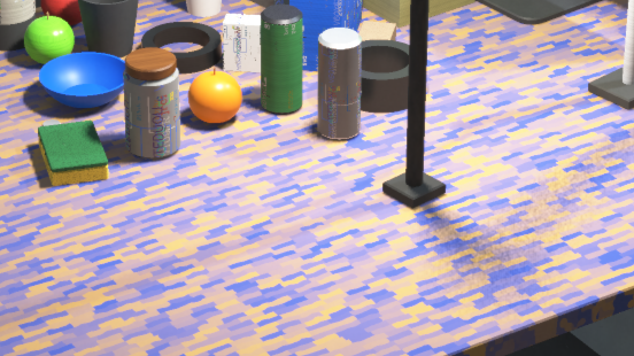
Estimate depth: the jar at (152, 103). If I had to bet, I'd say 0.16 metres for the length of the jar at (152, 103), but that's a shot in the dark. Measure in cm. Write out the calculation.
True size ≈ 13.6 cm
Edges: (150, 47), (153, 158)
Size in the image = √((153 - 150)² + (158 - 47)²) = 111 px
Focal length ≈ 2140 px
Distance = focal length × true size / size in the image = 2140 × 13.6 / 111 = 262.2 cm
